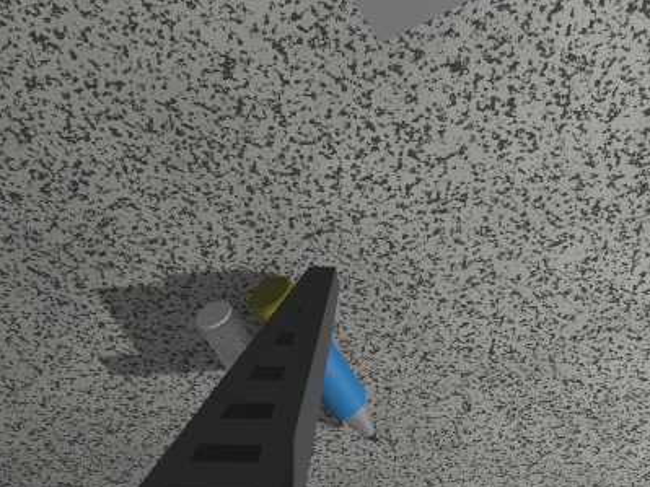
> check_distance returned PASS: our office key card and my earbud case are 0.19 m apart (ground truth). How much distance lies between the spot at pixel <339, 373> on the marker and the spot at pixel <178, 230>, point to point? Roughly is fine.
Approx. 0.07 m
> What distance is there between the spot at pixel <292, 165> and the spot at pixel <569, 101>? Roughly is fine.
Approx. 0.08 m
